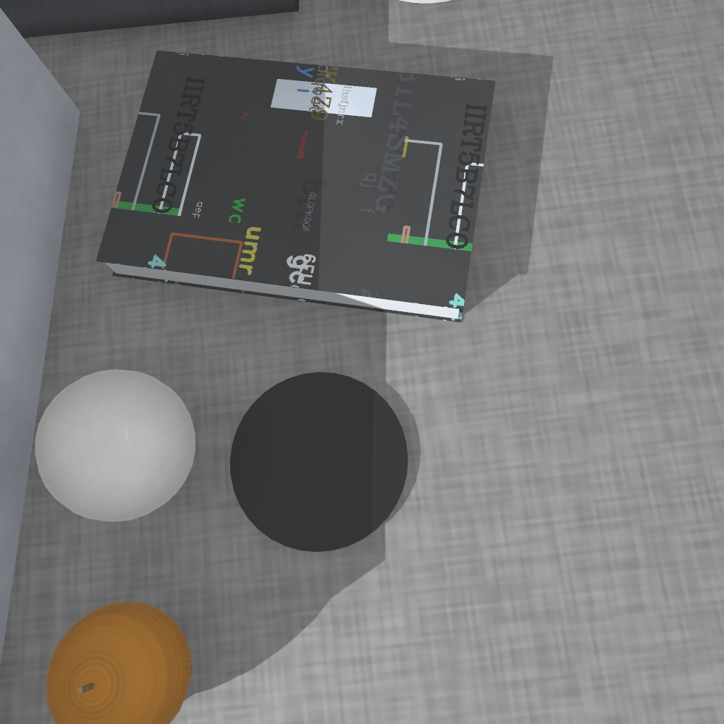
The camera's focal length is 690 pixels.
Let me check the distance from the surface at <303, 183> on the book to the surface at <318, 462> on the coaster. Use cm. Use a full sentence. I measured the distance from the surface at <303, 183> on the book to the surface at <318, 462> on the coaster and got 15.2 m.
Roughly 15.2 cm. The 15.2 m figure must have the wrong number or unit.
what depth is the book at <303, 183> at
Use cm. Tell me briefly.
Close to 37.9 cm.
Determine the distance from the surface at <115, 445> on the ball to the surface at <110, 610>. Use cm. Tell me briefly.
Around 7.6 cm, point to point.
